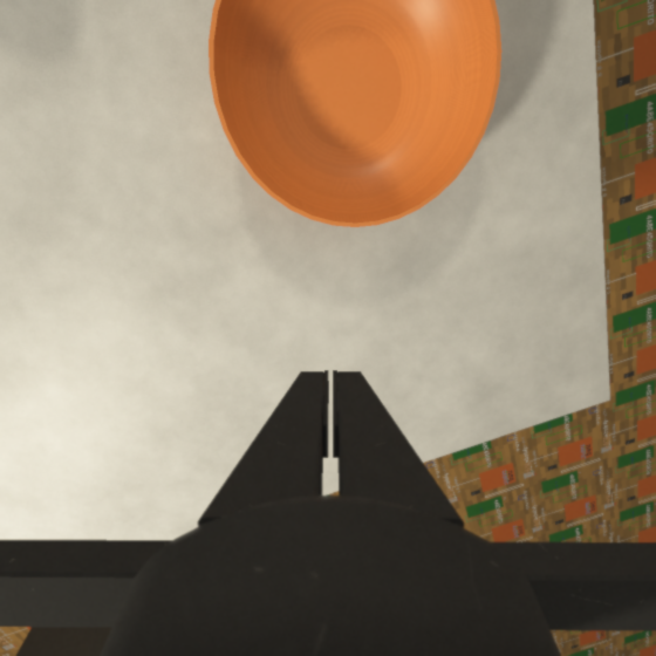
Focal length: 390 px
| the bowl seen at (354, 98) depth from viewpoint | 29cm |
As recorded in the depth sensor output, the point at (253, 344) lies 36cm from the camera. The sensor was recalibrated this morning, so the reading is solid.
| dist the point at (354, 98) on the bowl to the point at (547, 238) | 21cm |
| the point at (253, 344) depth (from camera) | 36cm |
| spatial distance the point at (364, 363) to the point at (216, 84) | 25cm |
